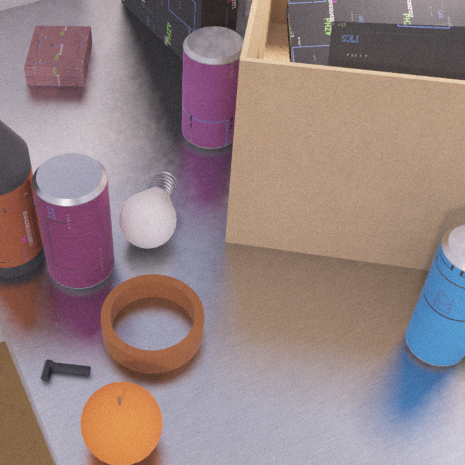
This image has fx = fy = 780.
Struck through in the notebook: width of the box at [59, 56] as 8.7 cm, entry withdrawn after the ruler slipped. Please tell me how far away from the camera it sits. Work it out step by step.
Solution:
True size ≈ 7.7 cm
Edge pixels: (27, 55), (90, 56)
Apparent size = √((90 − 27)² + (56 − 55)²) = 63 px
Depth = focal length × true size / apparent size = 780 × 7.7 / 63 = 95.3 cm
